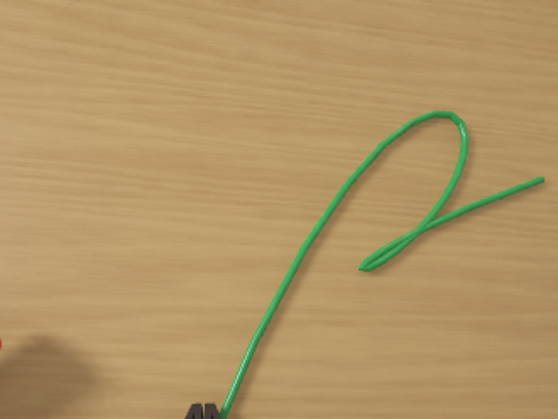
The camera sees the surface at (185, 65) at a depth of 19 centimetres.
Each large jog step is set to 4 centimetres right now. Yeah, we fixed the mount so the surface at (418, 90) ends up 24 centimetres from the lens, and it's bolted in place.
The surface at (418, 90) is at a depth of 24 centimetres.
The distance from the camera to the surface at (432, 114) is 23 centimetres.
